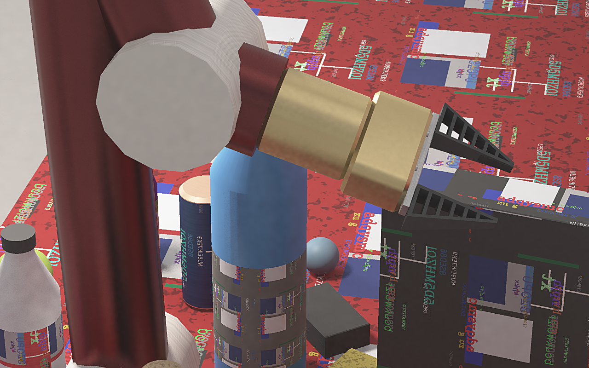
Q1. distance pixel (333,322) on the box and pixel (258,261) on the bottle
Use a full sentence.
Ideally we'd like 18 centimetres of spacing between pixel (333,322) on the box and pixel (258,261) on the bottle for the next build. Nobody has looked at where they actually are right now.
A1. Between pixel (333,322) on the box and pixel (258,261) on the bottle, the distance is 19 centimetres.

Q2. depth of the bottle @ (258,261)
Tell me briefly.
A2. The camera depth at the bottle @ (258,261) is 157 centimetres.

